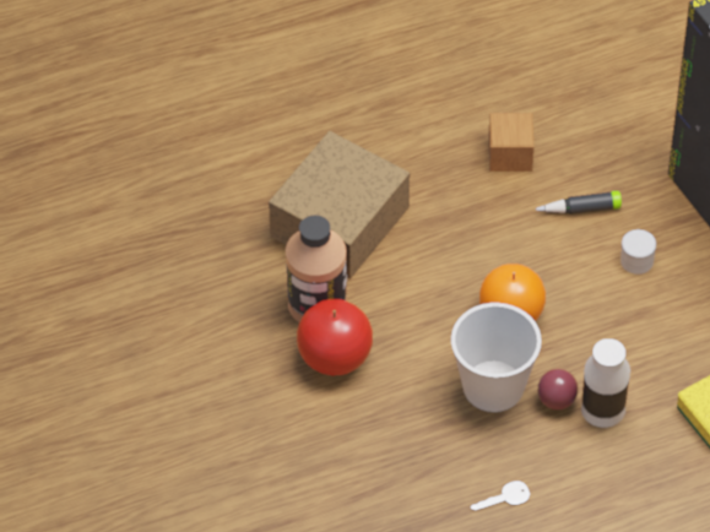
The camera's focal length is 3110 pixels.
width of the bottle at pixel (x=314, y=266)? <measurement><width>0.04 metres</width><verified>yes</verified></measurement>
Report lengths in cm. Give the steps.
Real size ≈ 4.0 cm (your figure)
There's nothing to calculate: the width is 4.0 cm.
